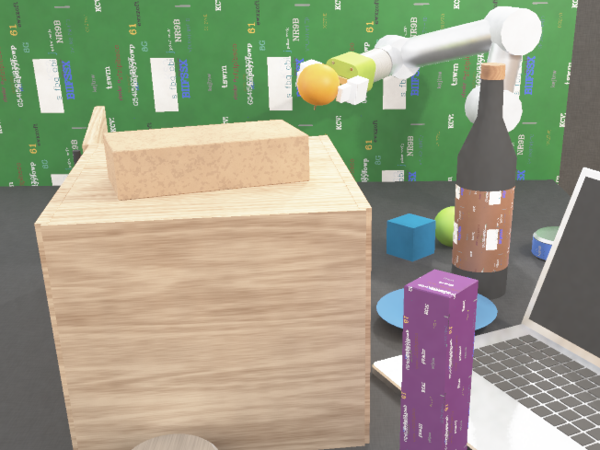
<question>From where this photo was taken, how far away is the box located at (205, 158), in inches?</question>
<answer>28</answer>
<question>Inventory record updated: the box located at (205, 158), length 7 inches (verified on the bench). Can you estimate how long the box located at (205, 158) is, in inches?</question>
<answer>7</answer>
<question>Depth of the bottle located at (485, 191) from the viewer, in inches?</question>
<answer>39</answer>
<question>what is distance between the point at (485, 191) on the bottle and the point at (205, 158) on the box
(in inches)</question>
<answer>17</answer>
